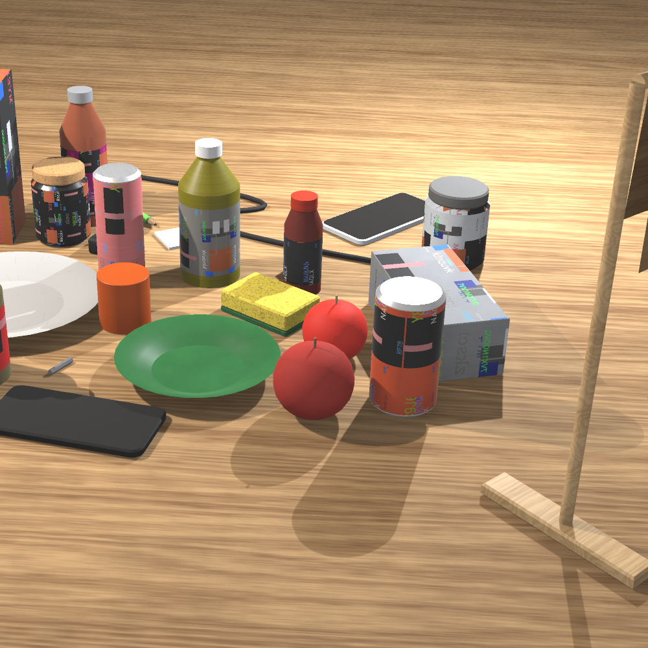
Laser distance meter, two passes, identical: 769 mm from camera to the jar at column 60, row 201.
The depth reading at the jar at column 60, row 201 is 769 mm.
